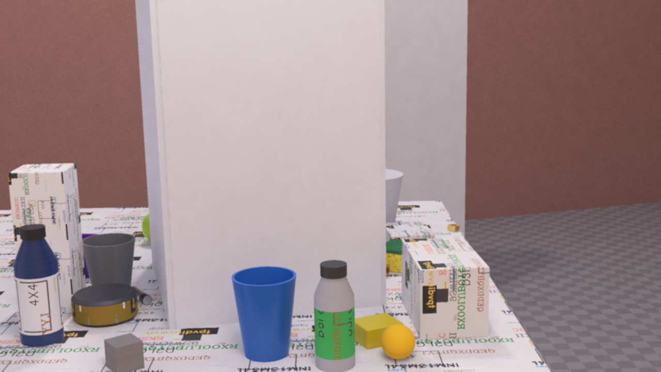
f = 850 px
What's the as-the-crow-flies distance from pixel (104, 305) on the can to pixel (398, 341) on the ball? Approximately 0.39m.
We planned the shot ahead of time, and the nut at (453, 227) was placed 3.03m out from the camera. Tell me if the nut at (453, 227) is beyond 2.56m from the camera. Yes.
